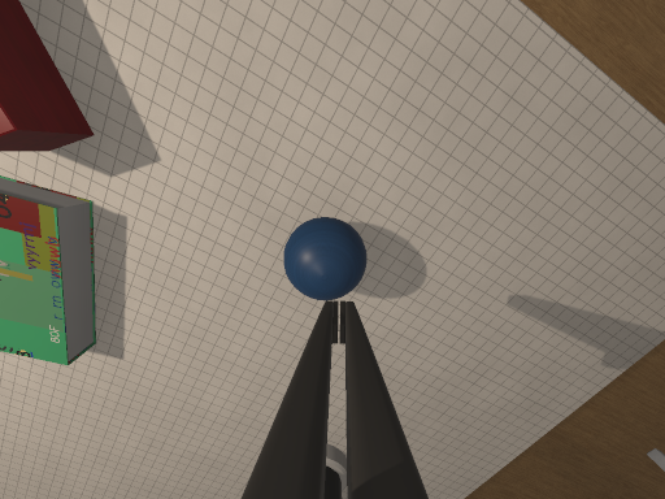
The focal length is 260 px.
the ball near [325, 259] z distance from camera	17.6 cm.
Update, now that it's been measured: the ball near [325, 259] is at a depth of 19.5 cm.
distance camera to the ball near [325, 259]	19.5 cm.
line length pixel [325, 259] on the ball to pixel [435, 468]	41.1 cm.
